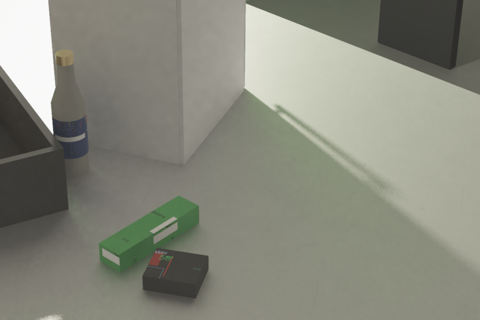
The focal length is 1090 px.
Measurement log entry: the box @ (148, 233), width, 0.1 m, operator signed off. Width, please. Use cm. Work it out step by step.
Physical size = 10.0 cm (your figure)
Answer: 10.0 cm
